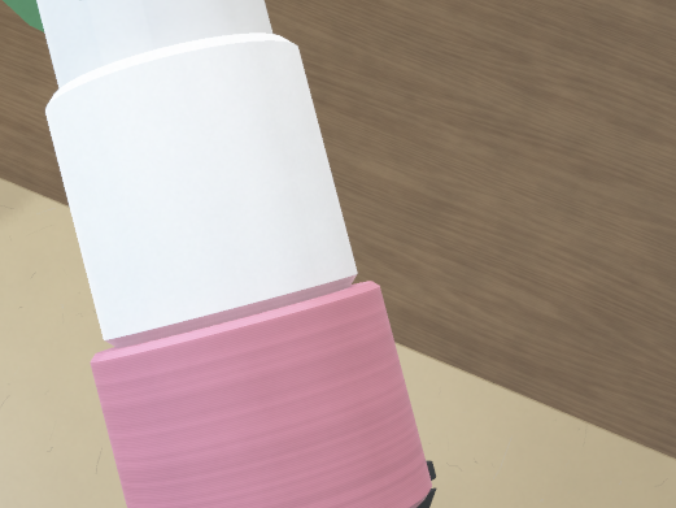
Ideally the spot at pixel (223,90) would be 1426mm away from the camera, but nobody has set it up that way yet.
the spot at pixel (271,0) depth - 1637mm
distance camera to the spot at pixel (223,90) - 295mm
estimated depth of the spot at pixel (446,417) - 719mm
